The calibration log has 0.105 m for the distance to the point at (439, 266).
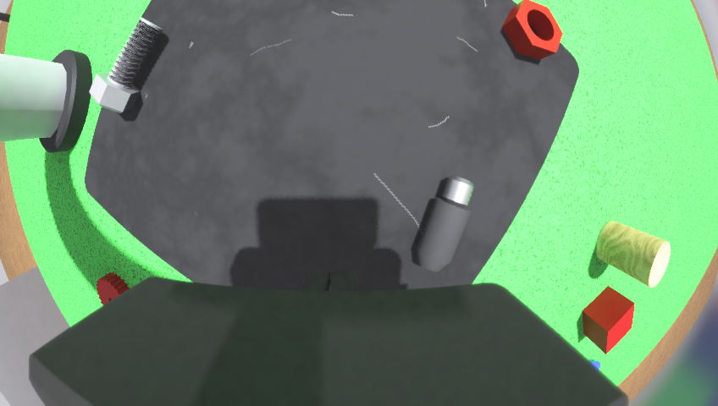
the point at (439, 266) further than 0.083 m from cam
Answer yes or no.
yes
